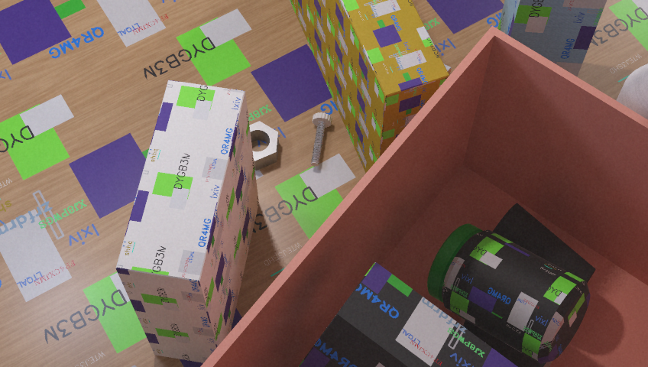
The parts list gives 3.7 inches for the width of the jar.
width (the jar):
3.7 inches
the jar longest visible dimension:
6.4 inches
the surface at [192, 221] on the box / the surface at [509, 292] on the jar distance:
12.8 inches
